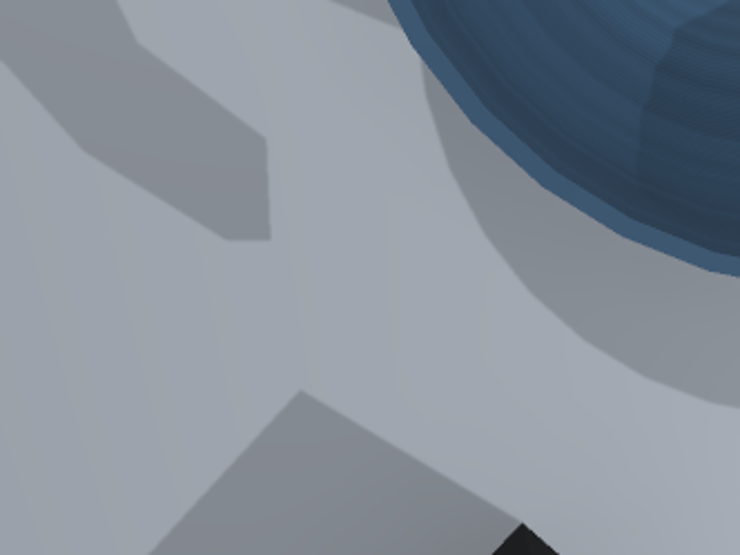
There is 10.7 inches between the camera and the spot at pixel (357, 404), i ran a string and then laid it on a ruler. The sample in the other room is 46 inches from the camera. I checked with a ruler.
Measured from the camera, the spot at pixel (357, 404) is 10.7 inches away.
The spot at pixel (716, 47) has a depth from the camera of 9.7 inches.
